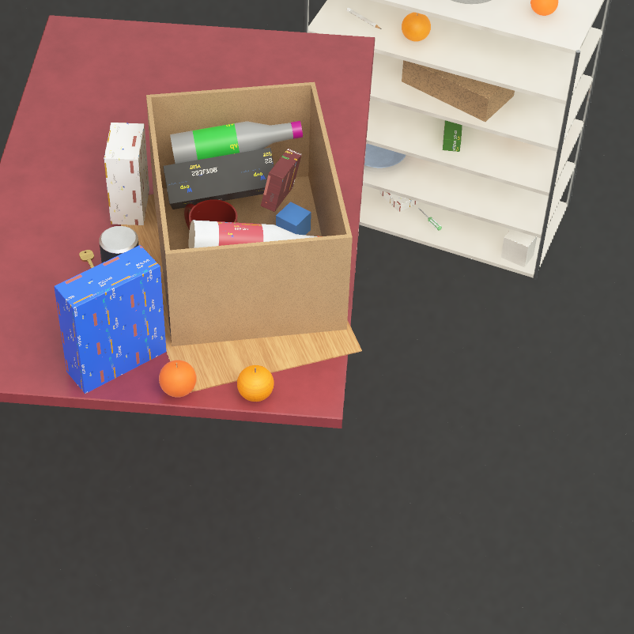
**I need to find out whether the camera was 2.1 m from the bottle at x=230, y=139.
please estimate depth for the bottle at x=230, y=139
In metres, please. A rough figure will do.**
2.6

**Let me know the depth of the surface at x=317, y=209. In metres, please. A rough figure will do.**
2.8

